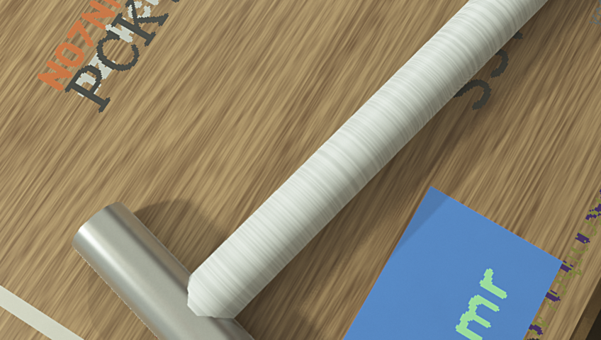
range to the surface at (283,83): 31 cm
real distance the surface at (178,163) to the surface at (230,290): 7 cm
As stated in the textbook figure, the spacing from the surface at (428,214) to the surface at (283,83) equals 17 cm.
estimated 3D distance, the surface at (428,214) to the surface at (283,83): 17 cm
